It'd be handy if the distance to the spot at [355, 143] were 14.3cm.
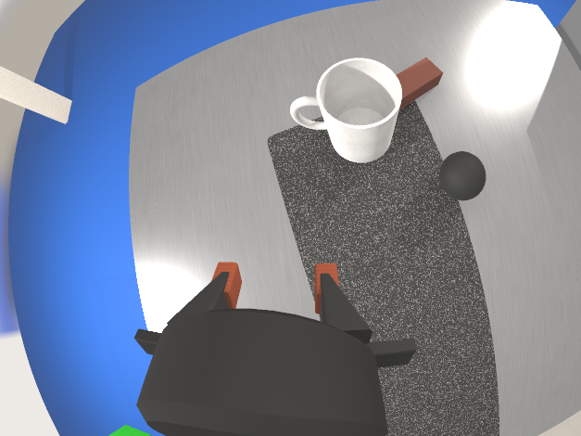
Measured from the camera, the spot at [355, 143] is 24.6cm away.
